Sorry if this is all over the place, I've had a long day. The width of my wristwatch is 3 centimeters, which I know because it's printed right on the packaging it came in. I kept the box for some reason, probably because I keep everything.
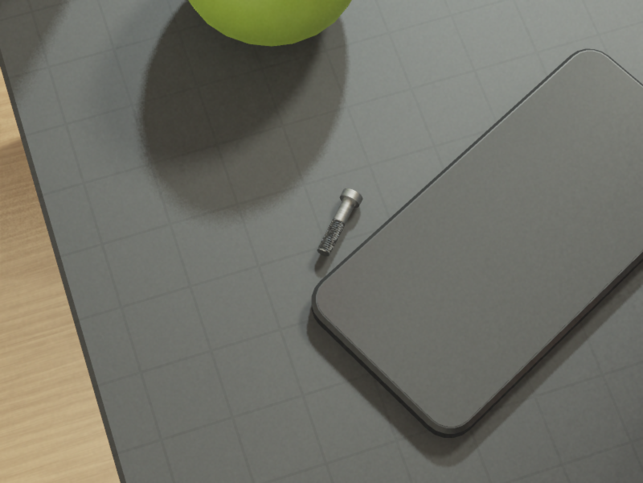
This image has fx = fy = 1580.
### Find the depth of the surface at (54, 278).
Approx. 155.4 centimeters

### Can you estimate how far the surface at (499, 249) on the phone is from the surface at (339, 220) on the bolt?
Approx. 5.7 centimeters

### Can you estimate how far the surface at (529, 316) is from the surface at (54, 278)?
Approx. 106.4 centimeters

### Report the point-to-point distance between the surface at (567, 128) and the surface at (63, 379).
Approx. 101.3 centimeters

